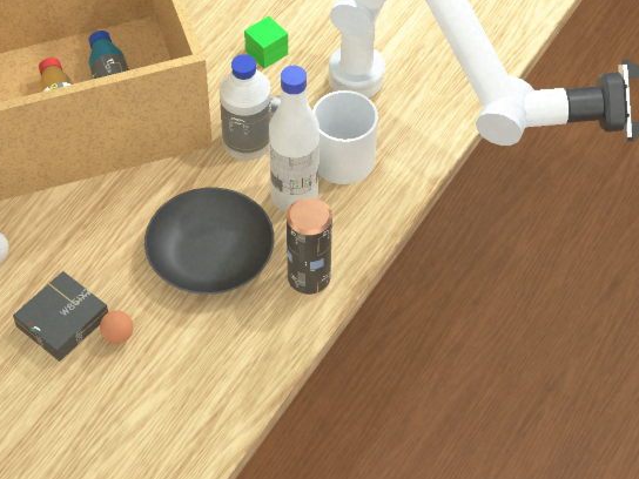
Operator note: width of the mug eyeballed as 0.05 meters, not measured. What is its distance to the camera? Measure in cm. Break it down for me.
Actual span ≈ 7.0 cm
Edge pixels: (320, 139), (376, 134)
Span in pixels = √((376 - 320)² + (139 - 134)²) = 56 px
Focal length ≈ 1500 px
Depth = focal length × actual span / span in pixels = 1500 × 7.0 / 56 = 187.5 cm
